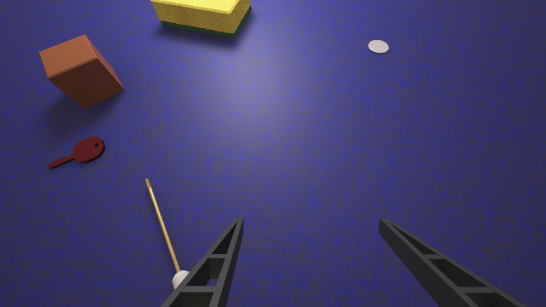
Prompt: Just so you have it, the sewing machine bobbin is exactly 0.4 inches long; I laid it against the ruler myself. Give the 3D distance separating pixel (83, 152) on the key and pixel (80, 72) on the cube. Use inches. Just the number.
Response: 3.1

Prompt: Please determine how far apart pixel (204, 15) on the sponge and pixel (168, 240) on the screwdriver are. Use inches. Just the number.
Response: 10.3

